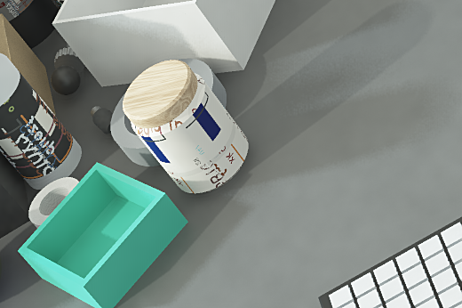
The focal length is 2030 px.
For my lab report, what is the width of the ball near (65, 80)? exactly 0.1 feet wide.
0.1 feet

